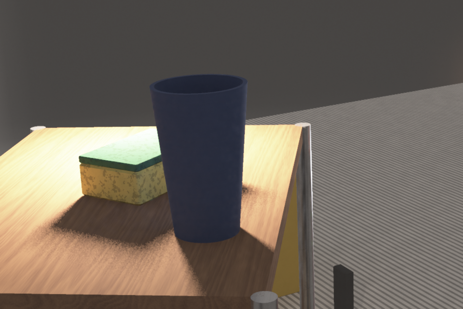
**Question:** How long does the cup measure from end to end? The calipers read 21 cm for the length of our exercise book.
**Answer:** 11.9 cm

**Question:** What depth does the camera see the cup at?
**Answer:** 58.8 cm

